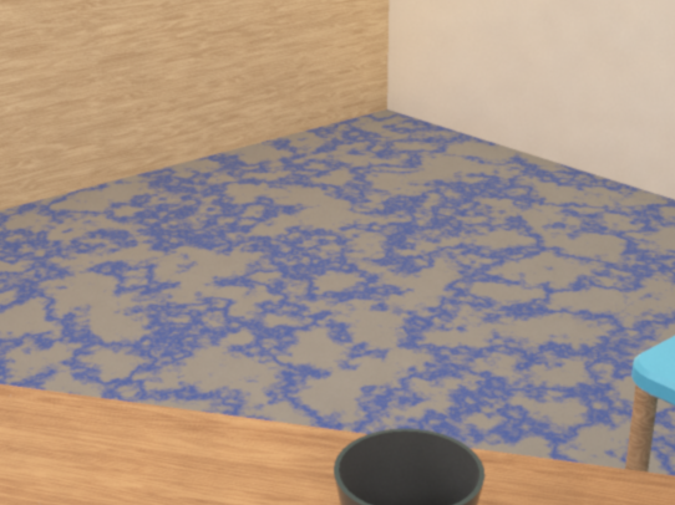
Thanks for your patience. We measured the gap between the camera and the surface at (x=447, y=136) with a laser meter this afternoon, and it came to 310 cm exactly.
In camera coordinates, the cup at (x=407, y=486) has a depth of 58 cm.
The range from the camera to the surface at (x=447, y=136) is 310 cm.
